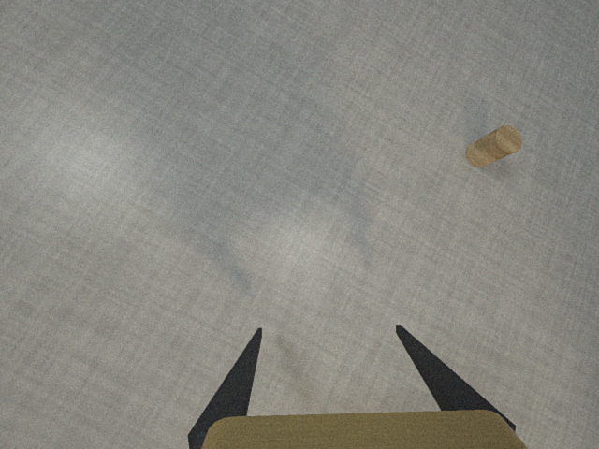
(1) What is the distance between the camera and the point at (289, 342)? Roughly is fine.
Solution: 7 inches.
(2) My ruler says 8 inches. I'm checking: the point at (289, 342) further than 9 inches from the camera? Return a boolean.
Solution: False
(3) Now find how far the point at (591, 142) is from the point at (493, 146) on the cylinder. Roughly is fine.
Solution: 6 inches.
